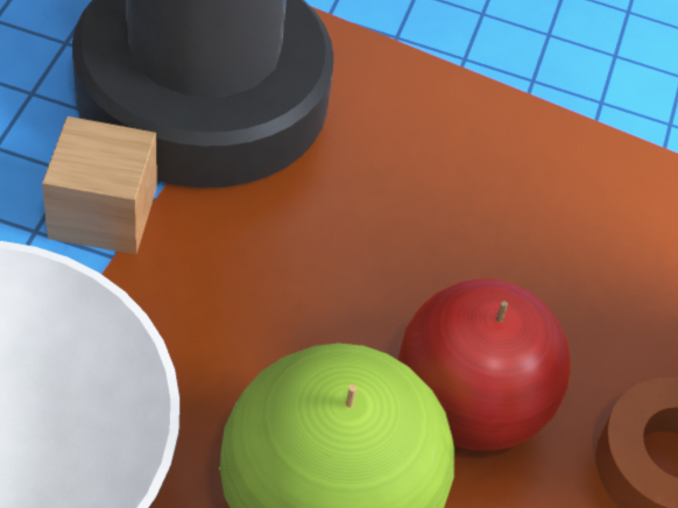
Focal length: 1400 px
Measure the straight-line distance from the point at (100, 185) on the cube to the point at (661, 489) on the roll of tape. About 9.7in.
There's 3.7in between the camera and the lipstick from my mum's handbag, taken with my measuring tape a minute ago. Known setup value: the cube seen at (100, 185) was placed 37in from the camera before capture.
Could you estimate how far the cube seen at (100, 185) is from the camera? 37in.
